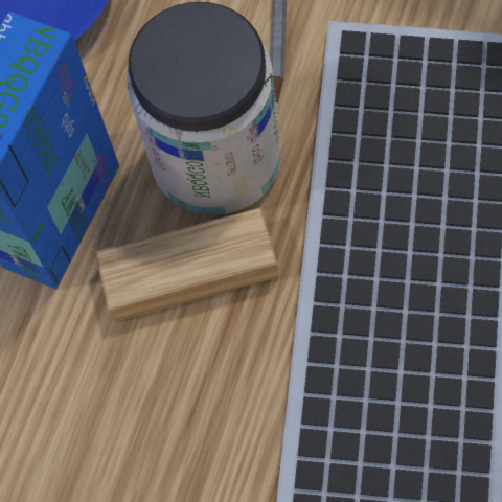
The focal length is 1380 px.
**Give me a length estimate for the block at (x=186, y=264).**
around 0.103 metres

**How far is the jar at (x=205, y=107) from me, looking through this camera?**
around 0.751 metres

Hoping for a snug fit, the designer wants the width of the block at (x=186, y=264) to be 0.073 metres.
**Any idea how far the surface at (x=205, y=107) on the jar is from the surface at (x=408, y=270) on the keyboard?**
around 0.171 metres

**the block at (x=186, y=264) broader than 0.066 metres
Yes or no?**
no

